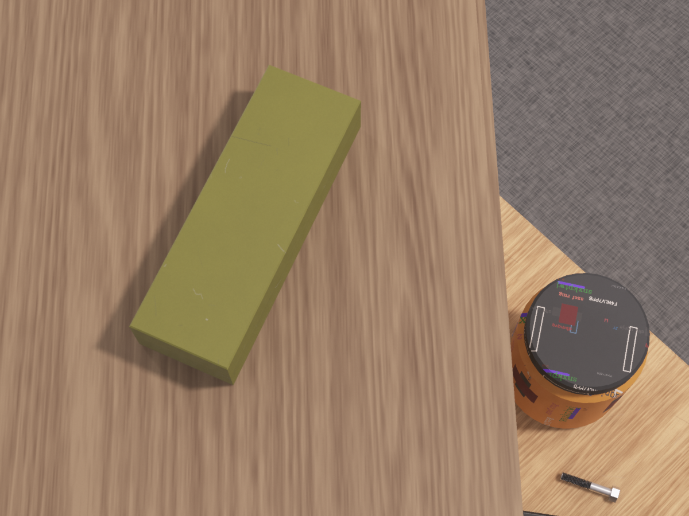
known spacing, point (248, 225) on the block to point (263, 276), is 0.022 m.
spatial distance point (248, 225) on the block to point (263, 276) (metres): 0.022
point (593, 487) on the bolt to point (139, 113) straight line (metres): 0.458
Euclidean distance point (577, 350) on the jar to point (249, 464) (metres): 0.351
